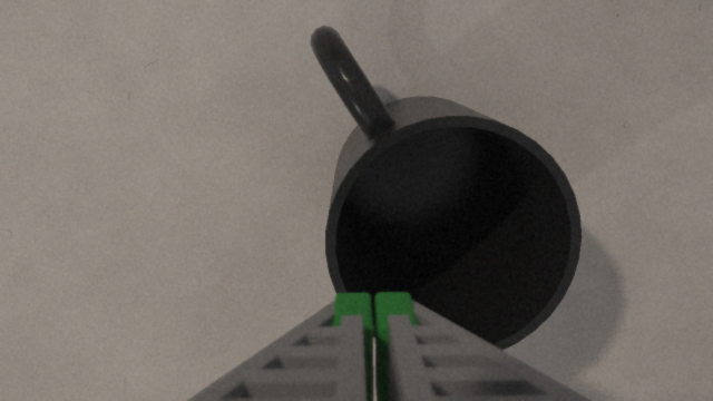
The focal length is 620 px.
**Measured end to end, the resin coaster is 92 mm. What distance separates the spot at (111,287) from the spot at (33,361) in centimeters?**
Just about 5.2 cm.

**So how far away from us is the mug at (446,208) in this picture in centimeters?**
Its depth is about 25.9 cm.

